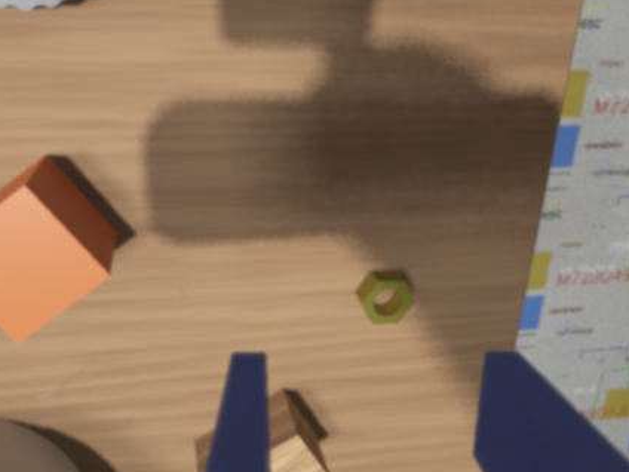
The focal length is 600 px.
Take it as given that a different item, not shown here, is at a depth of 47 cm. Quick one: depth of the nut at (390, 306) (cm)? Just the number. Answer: 21.1
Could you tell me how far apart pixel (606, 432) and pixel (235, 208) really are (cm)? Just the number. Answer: 146.4
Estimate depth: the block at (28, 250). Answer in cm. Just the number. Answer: 14.5
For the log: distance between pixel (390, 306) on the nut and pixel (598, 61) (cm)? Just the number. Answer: 101.8
